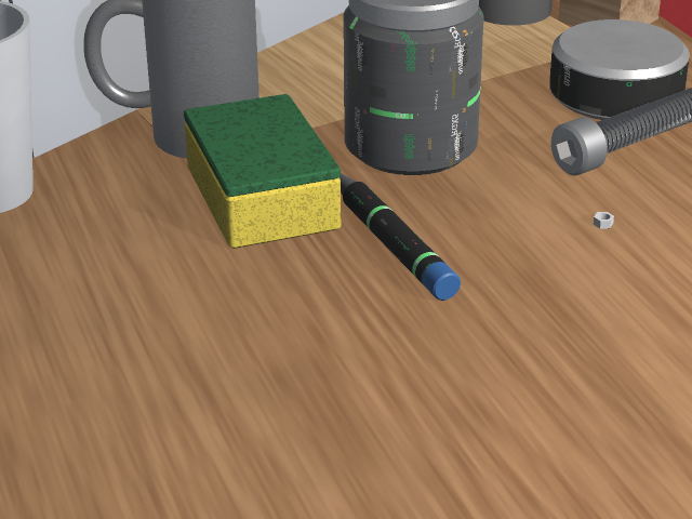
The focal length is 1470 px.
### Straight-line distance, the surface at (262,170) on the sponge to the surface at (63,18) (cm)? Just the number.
16.7

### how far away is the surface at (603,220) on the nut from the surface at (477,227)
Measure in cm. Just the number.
6.9

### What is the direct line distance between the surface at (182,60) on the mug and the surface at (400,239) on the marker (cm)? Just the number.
17.4

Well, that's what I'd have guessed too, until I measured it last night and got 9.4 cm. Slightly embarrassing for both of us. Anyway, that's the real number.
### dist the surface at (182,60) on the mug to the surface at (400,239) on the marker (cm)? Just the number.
9.4

